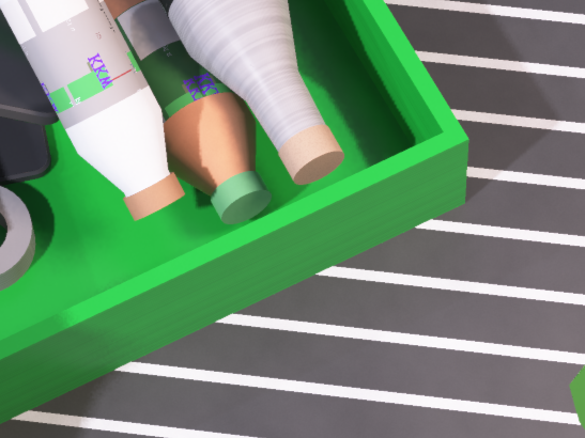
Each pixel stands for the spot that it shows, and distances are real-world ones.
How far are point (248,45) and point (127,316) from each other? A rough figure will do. 16 centimetres
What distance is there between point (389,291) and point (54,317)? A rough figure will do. 19 centimetres
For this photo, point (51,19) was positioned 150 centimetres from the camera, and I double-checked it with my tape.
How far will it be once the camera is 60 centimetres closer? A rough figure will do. 90 centimetres
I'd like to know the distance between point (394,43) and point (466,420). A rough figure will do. 21 centimetres
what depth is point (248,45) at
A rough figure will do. 153 centimetres
